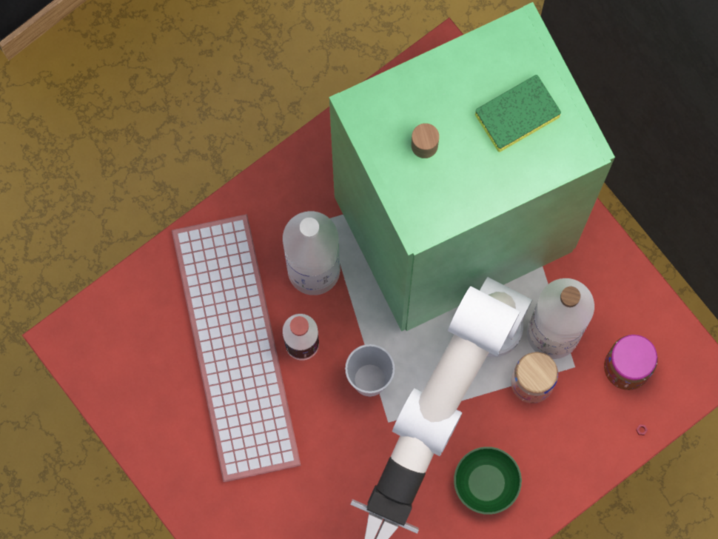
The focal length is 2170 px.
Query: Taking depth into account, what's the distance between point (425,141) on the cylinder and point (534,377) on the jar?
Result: 2 ft
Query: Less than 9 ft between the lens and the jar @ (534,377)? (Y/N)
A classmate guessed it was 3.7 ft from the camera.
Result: N
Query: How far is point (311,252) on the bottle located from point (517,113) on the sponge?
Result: 1.6 ft
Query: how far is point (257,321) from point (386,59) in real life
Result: 4.1 ft
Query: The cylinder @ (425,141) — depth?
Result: 9.9 ft
